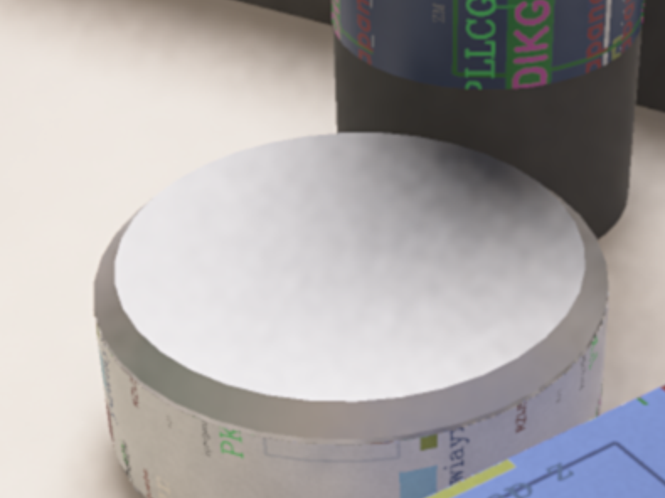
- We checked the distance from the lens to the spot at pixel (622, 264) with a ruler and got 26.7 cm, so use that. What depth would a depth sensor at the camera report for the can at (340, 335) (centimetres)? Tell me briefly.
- 21.1 cm.
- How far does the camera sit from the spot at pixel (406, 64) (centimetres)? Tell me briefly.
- The camera is 25.2 cm from the spot at pixel (406, 64).
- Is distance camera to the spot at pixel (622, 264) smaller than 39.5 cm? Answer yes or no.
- yes
